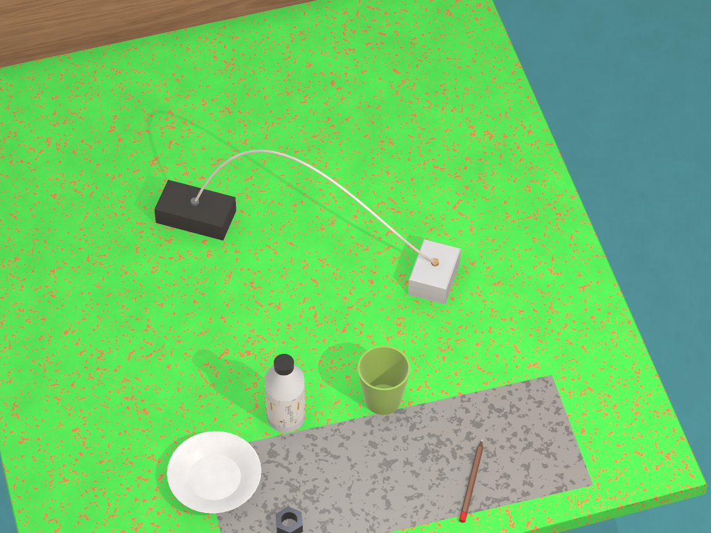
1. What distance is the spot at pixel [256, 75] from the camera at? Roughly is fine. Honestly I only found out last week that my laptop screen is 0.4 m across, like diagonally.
About 3.7 m.
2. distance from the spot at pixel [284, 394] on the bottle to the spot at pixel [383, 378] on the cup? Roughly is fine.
0.2 m
